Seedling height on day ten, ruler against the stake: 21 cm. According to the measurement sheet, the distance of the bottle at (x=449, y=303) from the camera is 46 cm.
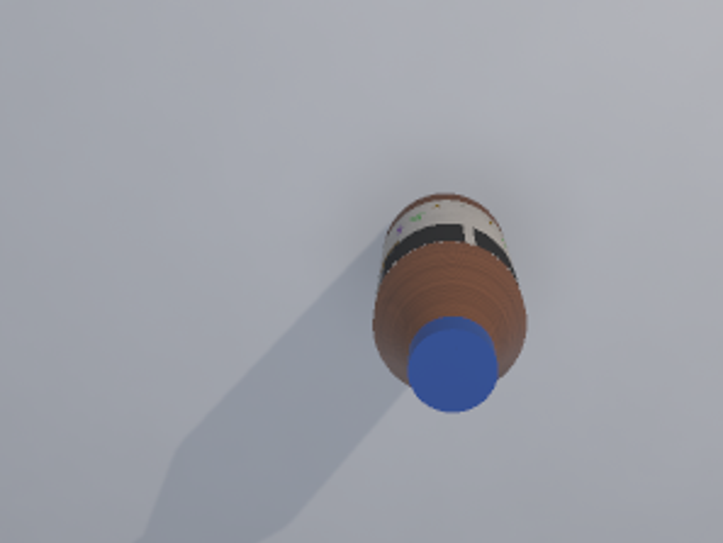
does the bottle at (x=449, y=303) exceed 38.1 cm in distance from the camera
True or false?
True.
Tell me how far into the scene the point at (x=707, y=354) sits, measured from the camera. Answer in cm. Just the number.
64
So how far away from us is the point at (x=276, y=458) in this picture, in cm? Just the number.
68.3
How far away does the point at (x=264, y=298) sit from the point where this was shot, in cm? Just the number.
64.8
